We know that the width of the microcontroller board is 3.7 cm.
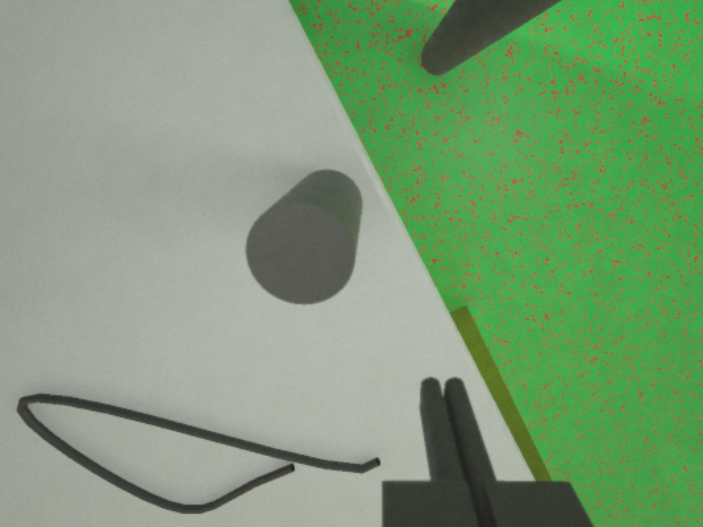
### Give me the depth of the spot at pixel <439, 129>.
Close to 97.6 cm.

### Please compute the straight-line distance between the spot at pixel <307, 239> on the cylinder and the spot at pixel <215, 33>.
Roughly 10.1 cm.

